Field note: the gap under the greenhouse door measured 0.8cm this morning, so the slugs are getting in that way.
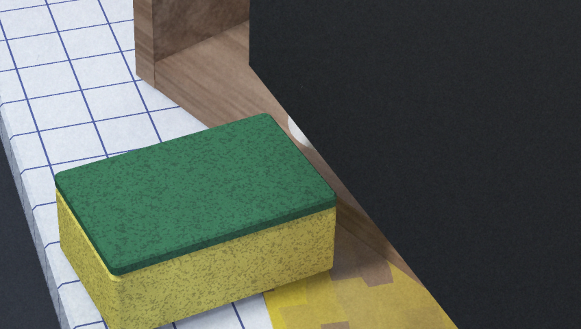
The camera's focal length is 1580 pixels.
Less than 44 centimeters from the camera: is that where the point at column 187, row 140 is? No
